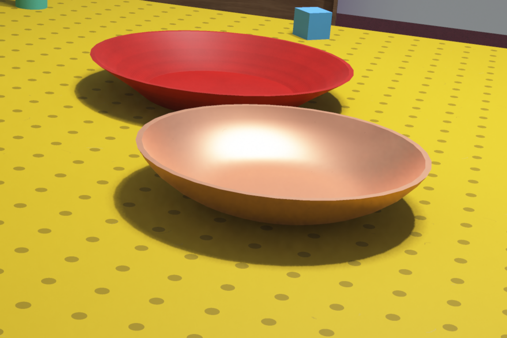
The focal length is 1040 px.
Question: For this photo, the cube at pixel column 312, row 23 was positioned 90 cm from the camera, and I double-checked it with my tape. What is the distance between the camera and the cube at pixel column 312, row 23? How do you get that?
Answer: Depth ~ 90.0 cm (from the question)
So the depth is 90.0 cm.
